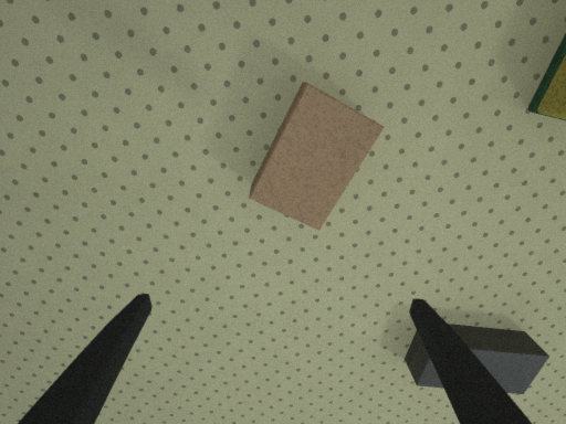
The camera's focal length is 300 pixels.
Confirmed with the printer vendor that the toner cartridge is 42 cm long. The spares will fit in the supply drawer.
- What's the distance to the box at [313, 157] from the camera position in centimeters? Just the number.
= 15.8
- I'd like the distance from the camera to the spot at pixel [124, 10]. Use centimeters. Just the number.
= 15
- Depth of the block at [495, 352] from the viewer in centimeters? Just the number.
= 22.1
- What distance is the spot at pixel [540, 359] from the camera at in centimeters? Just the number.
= 22.5
